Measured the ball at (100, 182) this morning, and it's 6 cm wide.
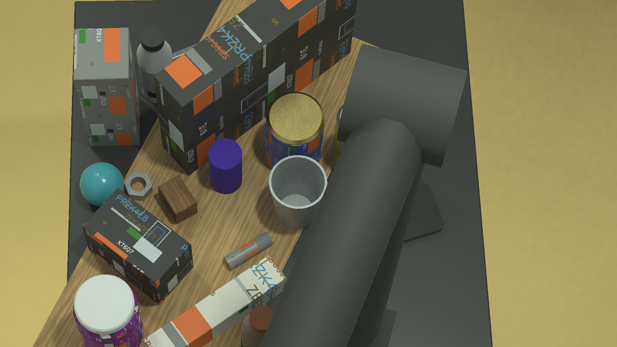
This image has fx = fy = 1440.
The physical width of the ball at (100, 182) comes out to 6 cm.
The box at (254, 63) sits 194 cm from the camera.
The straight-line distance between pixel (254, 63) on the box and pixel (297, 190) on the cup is 22 cm.
